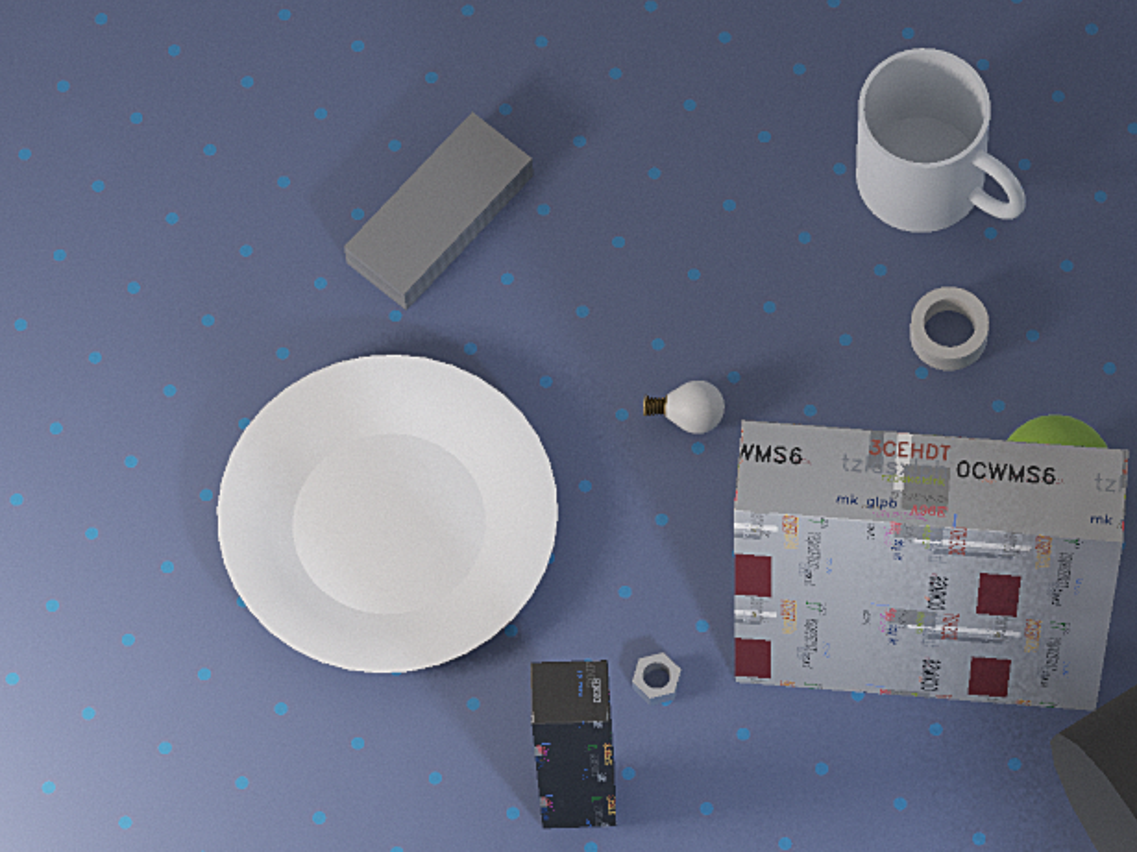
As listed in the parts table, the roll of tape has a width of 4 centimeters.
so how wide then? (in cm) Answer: 4 centimeters wide.
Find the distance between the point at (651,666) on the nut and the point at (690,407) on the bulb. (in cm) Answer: I get 14 centimeters.
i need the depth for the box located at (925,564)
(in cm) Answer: 292 centimeters.
